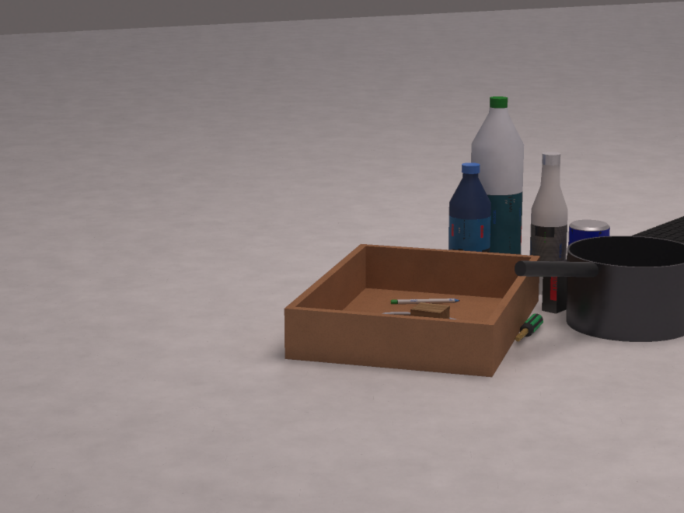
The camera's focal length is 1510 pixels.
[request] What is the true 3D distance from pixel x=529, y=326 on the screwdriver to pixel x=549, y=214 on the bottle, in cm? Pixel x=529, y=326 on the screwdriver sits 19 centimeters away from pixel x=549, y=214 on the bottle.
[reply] A string stretched from pixel x=529, y=326 on the screwdriver to pixel x=549, y=214 on the bottle would measure 19 centimeters.
